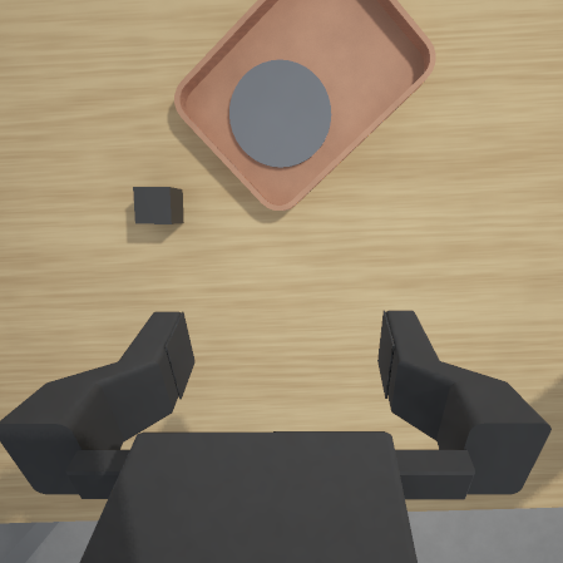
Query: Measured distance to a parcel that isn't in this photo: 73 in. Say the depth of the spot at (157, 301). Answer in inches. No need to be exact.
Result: 14 in
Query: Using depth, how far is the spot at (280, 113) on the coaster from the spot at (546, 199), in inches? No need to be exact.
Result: 10 in
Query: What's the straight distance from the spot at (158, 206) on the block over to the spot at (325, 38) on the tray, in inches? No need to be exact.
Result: 8 in
